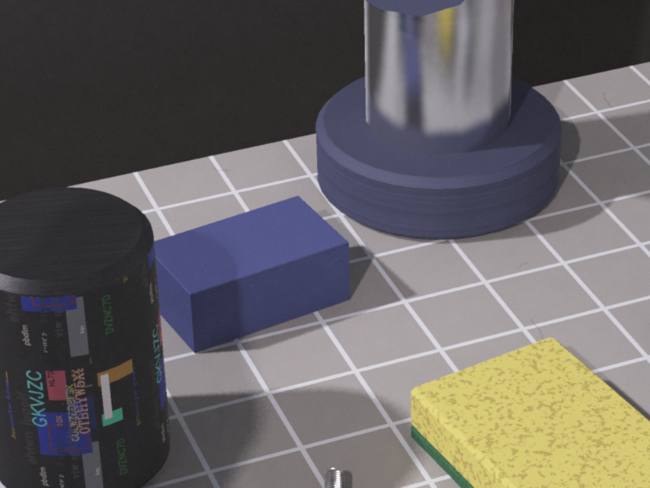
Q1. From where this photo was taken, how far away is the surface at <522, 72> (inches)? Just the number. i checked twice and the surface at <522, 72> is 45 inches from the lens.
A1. 45

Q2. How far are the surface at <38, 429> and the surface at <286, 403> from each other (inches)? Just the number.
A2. 4.6

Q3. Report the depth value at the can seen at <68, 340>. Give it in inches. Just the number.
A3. 28.3

